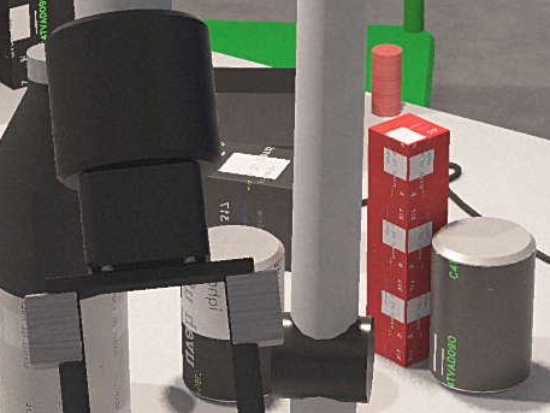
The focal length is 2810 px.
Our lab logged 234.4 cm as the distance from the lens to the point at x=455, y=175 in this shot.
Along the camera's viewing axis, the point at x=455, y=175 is 234.4 cm out.
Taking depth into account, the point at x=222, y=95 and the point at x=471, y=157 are 24.9 cm apart.
